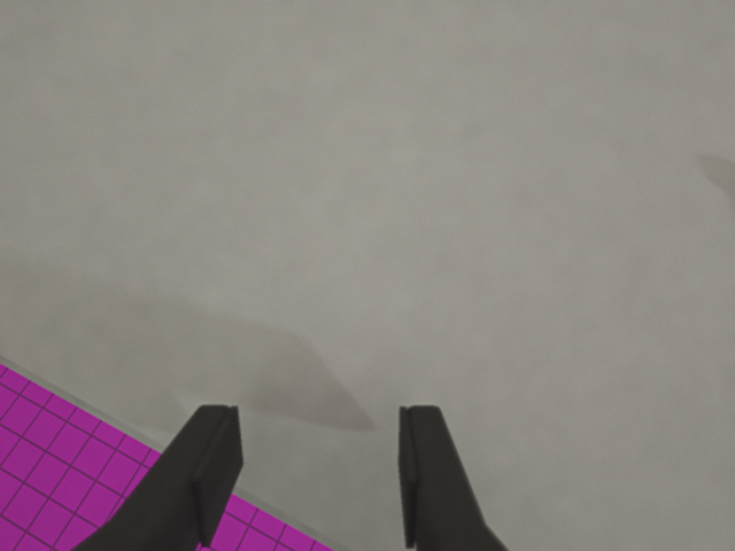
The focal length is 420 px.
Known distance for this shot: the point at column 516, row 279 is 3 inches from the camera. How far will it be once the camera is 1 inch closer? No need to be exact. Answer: 2 inches.
